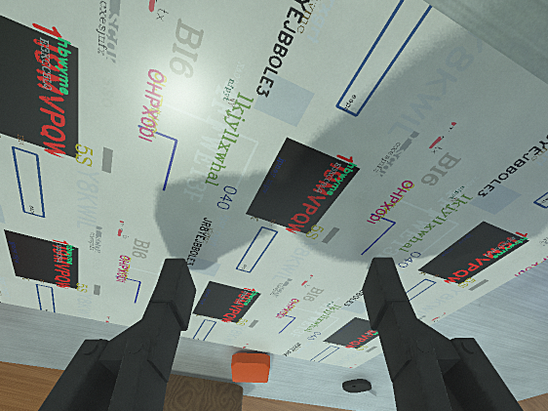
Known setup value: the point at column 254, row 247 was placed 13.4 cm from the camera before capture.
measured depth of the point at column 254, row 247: 13.4 cm.
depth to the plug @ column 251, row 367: 21 cm.
